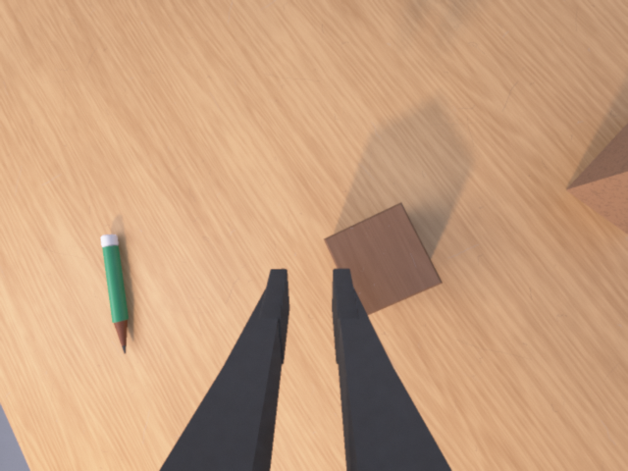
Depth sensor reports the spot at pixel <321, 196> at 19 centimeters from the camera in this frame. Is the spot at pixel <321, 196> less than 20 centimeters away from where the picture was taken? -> Yes.
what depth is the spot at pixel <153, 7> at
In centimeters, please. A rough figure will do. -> 22
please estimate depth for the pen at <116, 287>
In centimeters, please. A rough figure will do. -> 20
